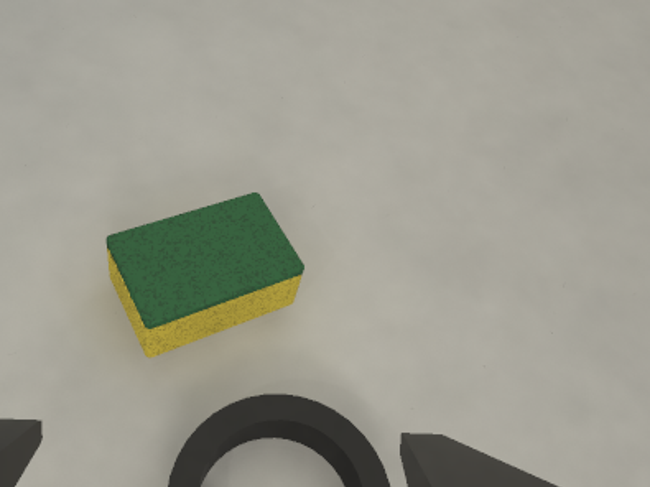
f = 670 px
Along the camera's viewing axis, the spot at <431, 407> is 0.368 m out.
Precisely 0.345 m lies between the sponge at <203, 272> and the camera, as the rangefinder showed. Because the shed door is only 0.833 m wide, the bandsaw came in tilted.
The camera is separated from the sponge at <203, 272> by 0.345 m.
